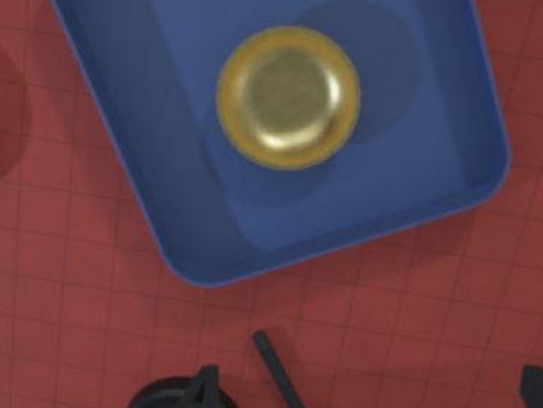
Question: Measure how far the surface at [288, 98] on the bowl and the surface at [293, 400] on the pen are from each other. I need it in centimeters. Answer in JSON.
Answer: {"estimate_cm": 21.3}

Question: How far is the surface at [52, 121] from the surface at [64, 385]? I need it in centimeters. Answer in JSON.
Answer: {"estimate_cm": 19.5}

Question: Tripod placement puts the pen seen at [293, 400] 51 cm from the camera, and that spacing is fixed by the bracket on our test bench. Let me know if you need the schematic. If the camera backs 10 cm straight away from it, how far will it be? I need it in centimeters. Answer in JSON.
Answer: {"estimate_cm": 61}

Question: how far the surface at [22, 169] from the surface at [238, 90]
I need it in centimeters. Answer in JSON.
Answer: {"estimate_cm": 15.3}

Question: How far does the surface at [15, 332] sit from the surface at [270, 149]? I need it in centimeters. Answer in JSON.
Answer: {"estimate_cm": 22.9}

